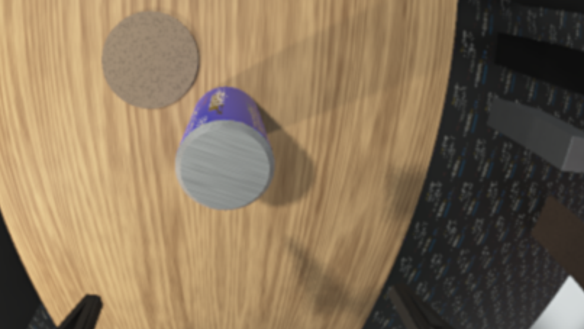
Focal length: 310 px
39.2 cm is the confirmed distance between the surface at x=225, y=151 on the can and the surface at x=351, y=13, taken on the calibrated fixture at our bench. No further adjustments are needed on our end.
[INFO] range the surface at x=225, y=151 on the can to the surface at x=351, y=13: 39.2 cm
